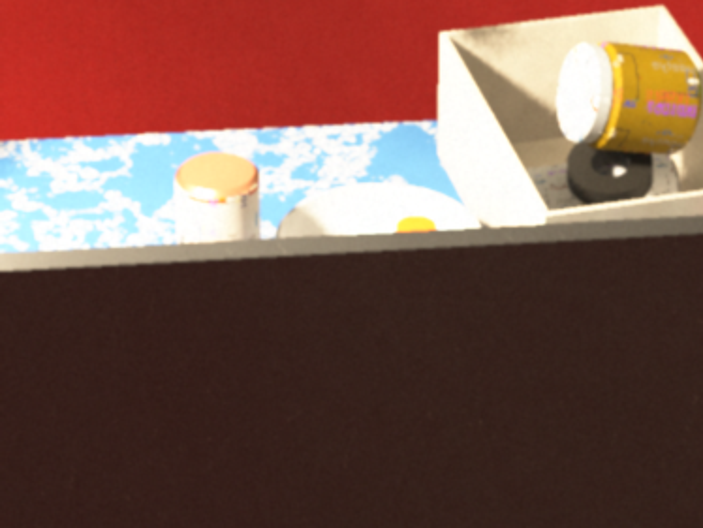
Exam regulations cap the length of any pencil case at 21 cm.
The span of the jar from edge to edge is 8 cm.
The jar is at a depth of 256 cm.
